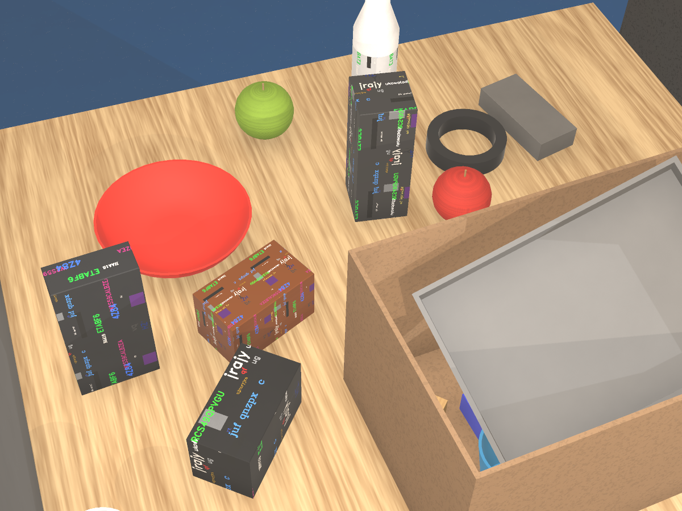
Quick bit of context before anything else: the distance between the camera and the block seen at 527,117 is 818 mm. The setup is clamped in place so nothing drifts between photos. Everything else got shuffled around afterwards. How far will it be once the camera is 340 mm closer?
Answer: That comes to 478 mm.
